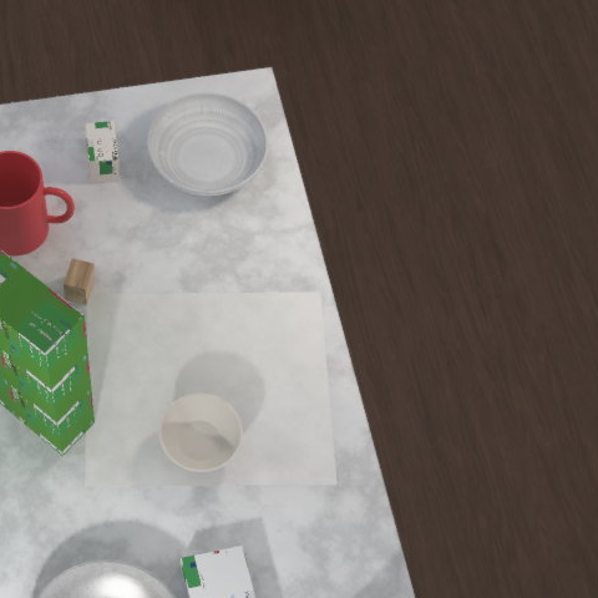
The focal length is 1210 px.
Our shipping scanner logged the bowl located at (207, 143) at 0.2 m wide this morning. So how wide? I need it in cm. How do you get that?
Actual size = 20.0 cm (given)
Answer: 20.0 cm
